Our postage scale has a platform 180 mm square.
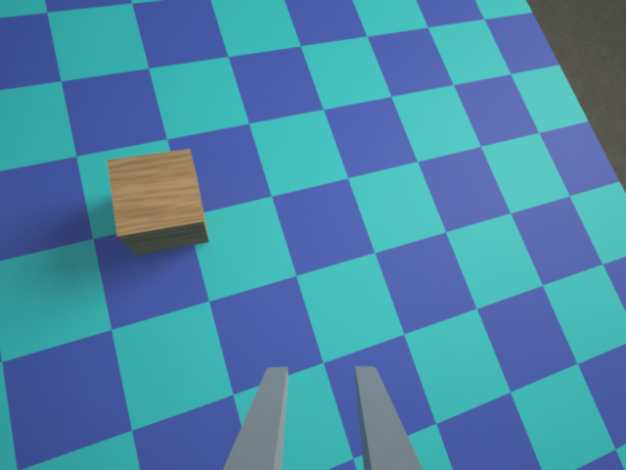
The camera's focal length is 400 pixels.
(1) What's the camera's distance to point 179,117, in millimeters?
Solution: 240 mm
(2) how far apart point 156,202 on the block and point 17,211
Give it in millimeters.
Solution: 85 mm
